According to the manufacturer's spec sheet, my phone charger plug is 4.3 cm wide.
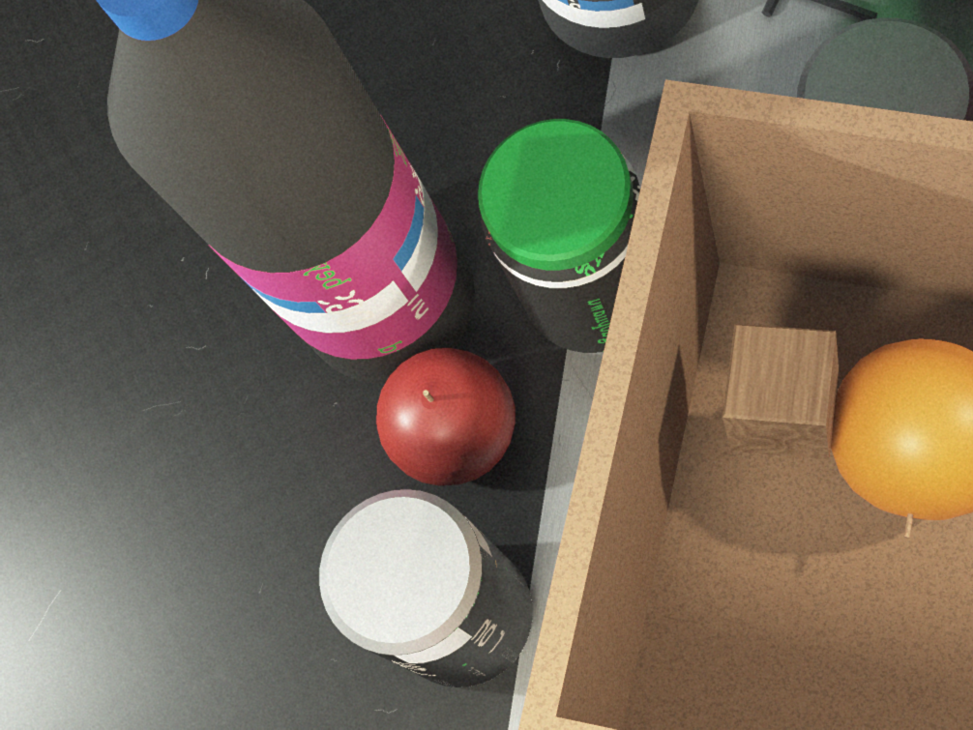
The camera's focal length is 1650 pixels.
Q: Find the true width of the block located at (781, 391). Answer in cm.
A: About 4 cm across.
